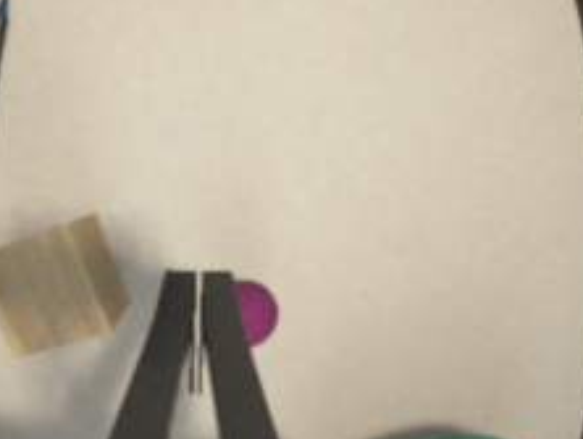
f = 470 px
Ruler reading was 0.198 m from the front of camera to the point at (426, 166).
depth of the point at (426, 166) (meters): 0.198
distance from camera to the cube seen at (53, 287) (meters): 0.14
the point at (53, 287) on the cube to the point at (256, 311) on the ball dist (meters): 0.069
